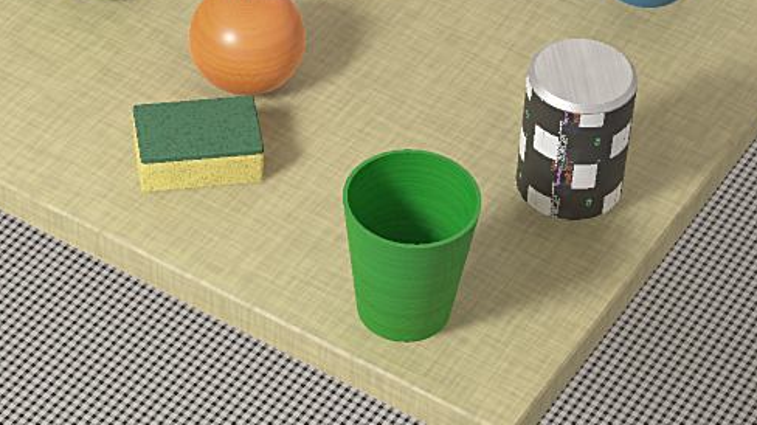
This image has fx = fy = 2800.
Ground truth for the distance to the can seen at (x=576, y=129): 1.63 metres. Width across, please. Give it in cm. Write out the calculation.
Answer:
Distance: about 163.0 cm (given)
Edges: (521, 122), (629, 136)
Apparent size = sqrt((629 - 521)^2 + (136 - 122)^2) = 109 px
Real size = distance * apparent size / focal length = 163.0 * 109 / 2800 = 6.3 cm
